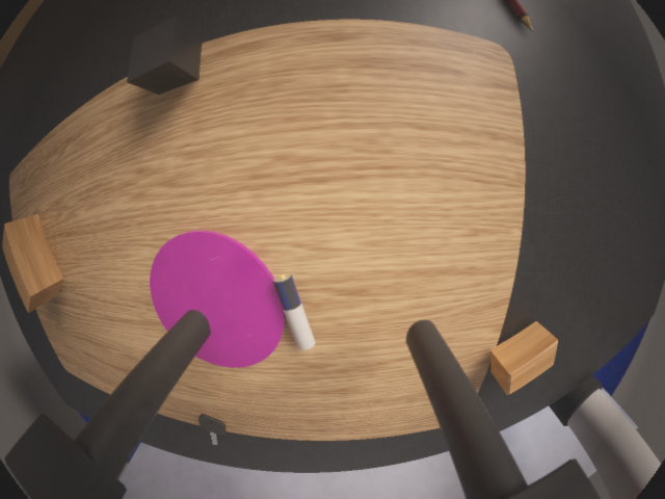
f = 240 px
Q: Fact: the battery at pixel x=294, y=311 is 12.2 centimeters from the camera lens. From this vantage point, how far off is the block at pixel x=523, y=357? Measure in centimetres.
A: 11.9 cm
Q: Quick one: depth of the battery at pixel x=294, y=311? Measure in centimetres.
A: 12.2 cm
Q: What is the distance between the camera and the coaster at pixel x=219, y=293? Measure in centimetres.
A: 12.7 cm
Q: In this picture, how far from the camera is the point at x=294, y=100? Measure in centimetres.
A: 10.3 cm
